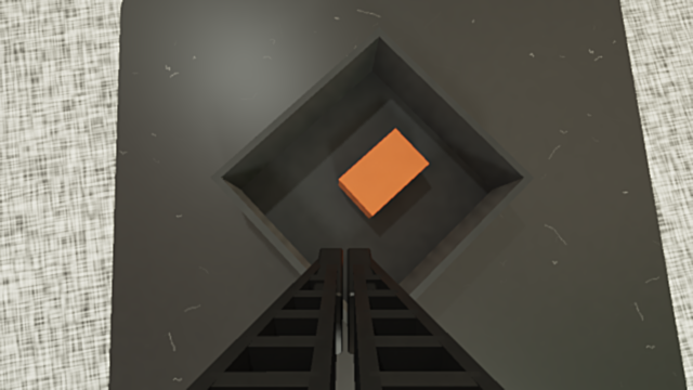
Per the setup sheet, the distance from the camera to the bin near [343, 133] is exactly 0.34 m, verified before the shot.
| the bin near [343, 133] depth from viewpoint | 0.34 m |
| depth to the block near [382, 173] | 0.31 m |
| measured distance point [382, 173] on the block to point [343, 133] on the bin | 0.06 m |
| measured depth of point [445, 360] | 0.09 m |
